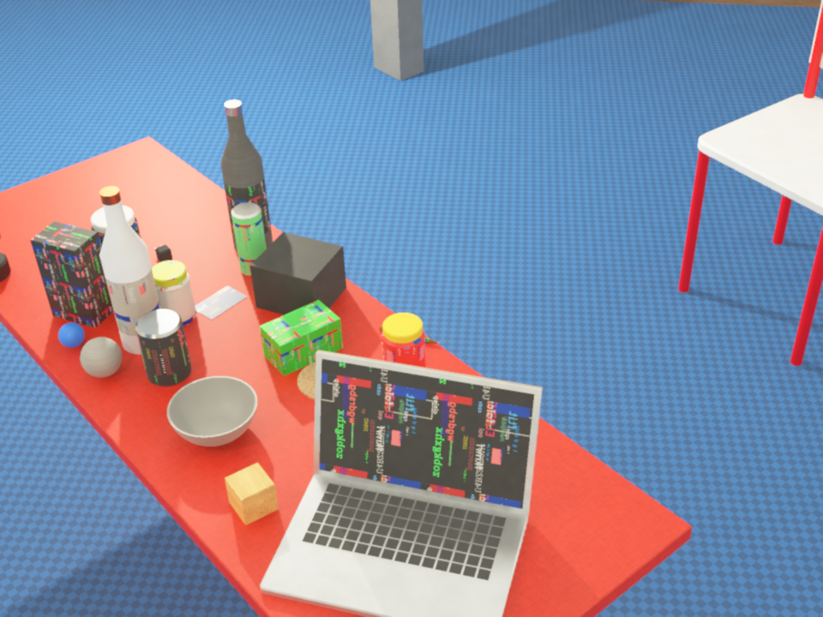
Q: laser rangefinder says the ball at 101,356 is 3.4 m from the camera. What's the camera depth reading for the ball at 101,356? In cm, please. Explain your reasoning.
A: Distance ≈ 340.0 cm (your figure)
No estimate is needed, so the answer is 340.0 cm.
